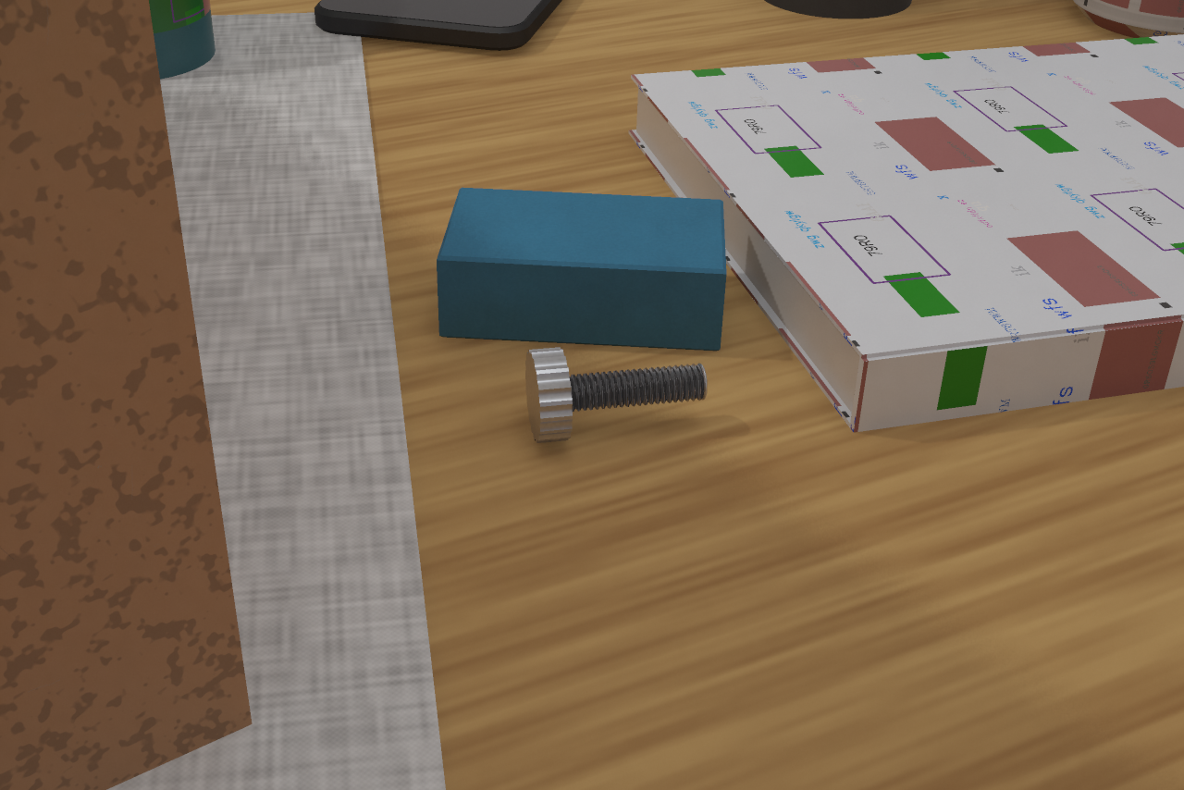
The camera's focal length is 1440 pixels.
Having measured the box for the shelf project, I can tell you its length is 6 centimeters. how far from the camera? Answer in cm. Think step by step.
True span = 6.0 cm (your figure)
Opposite edges: (436, 262), (726, 275)
Apparent span = sqrt((726 - 436)**2 + (275 - 262)**2) = 290 px
Depth = focal length * true span / apparent span = 1440 * 6.0 / 290 = 29.8 cm
